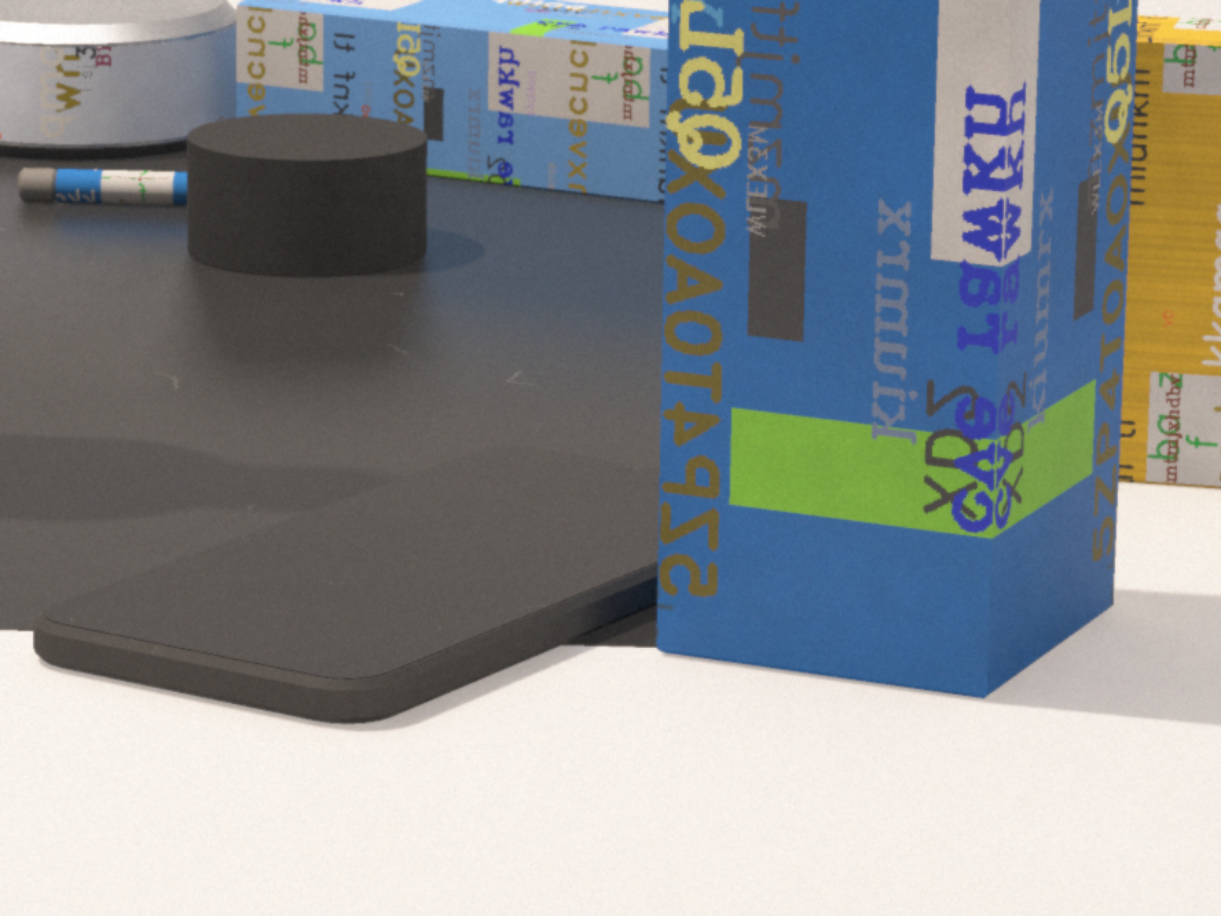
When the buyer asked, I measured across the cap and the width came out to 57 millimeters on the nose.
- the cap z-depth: 1339 millimeters
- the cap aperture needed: 57 millimeters
